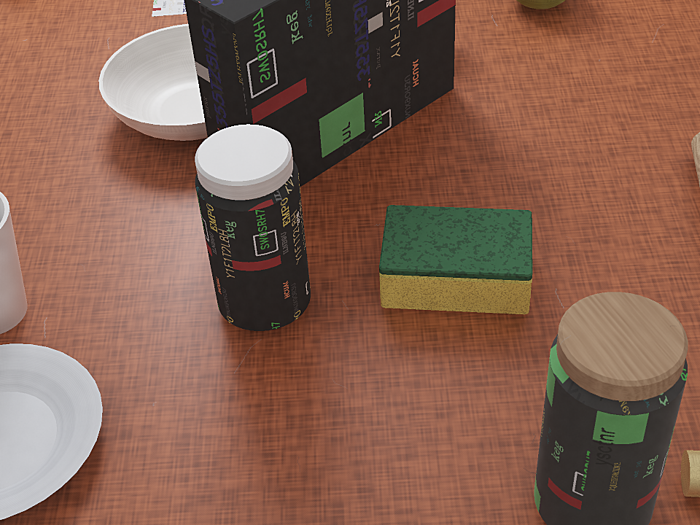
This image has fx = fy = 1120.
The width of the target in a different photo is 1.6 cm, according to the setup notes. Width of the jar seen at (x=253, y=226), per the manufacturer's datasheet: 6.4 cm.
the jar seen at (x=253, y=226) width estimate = 6.4 cm.
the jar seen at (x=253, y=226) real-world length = 14.1 cm.
